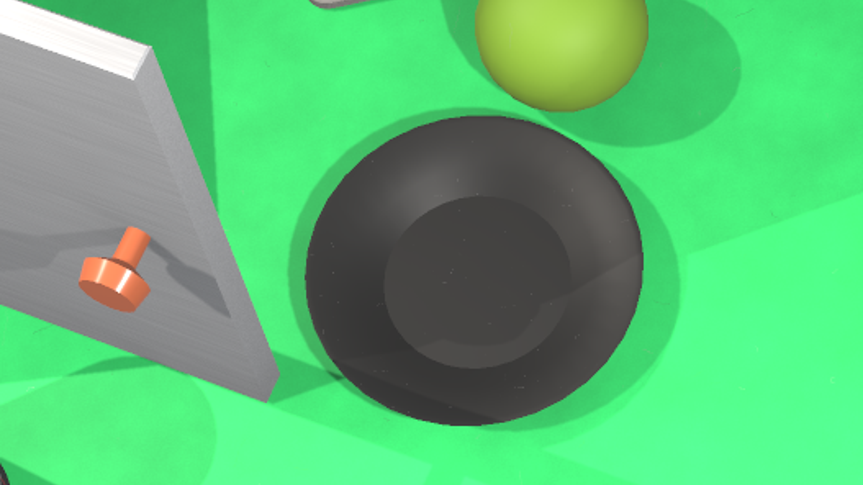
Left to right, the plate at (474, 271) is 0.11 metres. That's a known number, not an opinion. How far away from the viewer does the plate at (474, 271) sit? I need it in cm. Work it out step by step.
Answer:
True size = 11.0 cm, as given
Edges: (305, 270), (642, 270)
Apparent size = 642 - 305 = 337 px
Focal length ≈ 3620 px
Depth = focal length · true size / apparent size = 3620 · 11.0 / 337 = 118.2 cm
